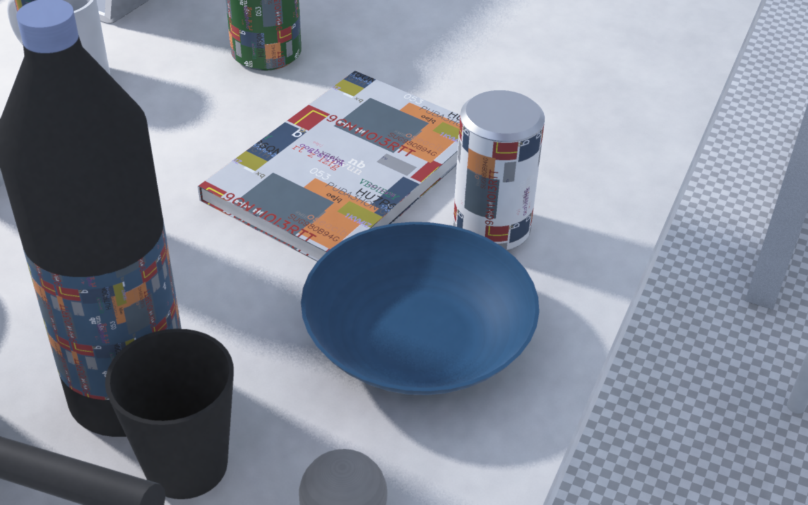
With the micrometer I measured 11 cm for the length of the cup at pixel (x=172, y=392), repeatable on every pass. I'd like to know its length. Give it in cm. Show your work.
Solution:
Real size = 11.0 cm (as stated)
There's nothing to calculate: the length is 11.0 cm.
